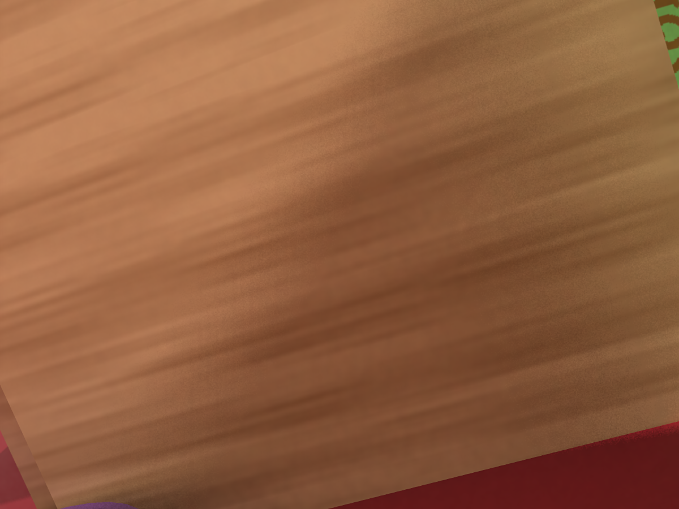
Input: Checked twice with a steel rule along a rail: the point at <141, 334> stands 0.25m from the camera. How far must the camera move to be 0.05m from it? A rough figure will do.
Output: Going by the figure you gave, it's 0.2m.
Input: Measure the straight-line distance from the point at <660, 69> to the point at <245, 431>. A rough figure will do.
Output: Straight line: 0.14m.
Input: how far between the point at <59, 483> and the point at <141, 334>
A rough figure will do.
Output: I get 0.05m.
